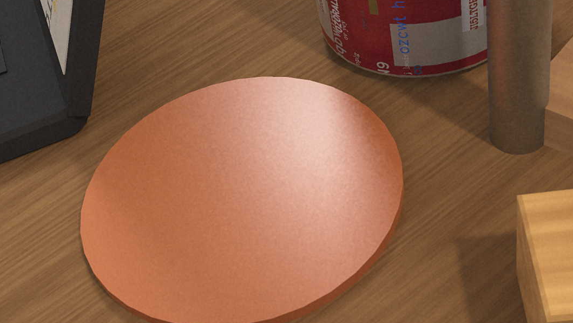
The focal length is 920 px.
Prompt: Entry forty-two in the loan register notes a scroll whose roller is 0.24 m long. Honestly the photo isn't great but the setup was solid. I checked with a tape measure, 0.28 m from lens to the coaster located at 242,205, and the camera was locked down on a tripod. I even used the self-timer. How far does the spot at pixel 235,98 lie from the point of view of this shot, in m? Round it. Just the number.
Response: 0.31

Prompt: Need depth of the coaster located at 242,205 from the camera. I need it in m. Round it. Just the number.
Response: 0.28

